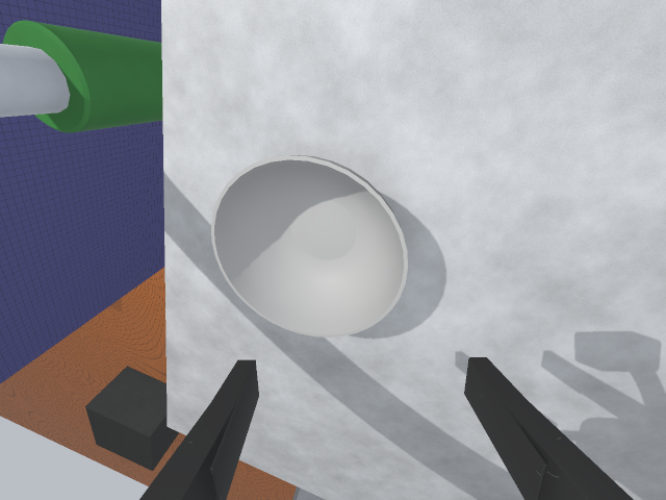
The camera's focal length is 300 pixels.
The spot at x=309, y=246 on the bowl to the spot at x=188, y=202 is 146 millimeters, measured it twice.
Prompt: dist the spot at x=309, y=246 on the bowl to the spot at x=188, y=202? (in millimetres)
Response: 146

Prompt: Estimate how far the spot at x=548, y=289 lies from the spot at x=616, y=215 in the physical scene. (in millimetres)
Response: 80

